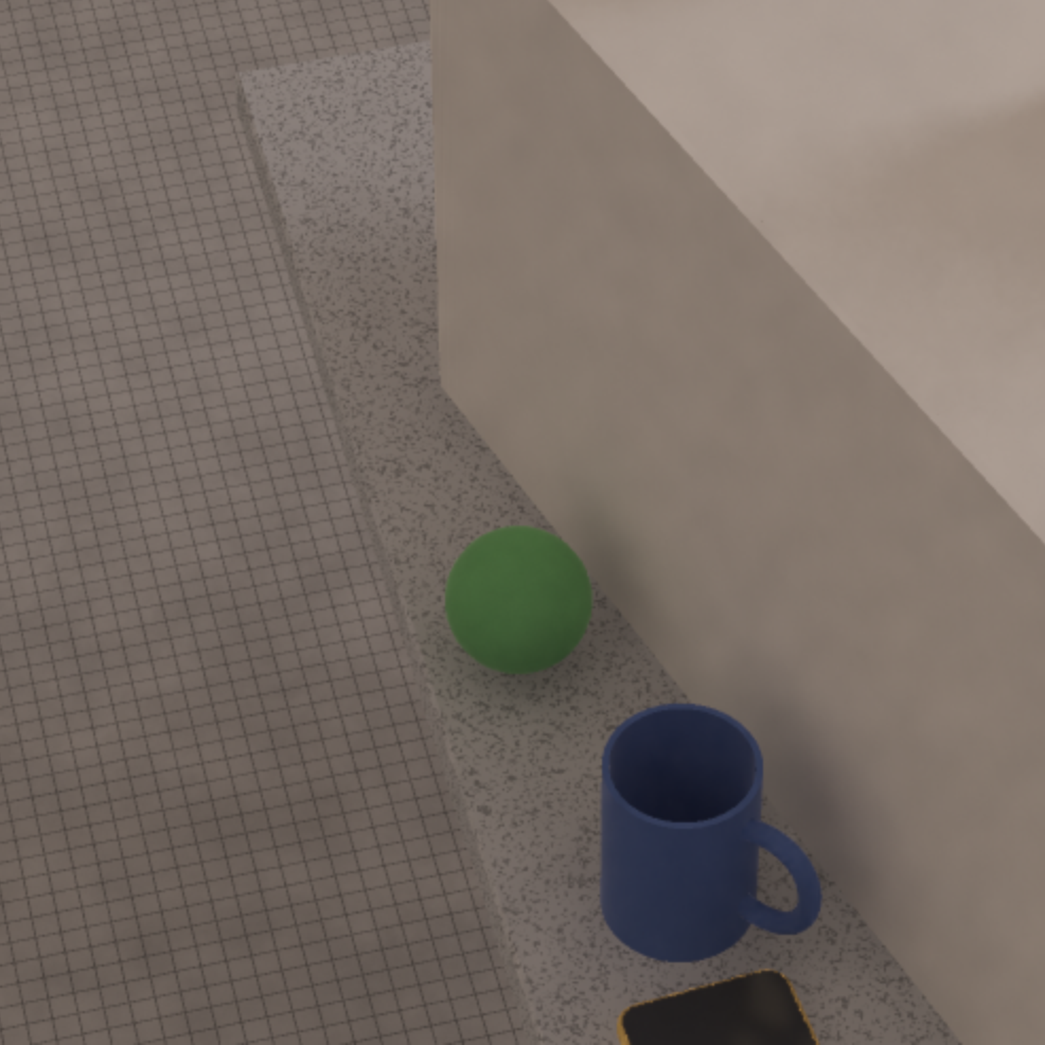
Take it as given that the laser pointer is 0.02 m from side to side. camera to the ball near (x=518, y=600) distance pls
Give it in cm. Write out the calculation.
Real size ≈ 6.5 cm
Opposite edges: (446, 599), (592, 599)
Size in the image = 592 - 446 = 146 px
Focal length ≈ 4000 px
Distance = focal length * real size / size in the image = 4000 * 6.5 / 146 = 178.1 cm
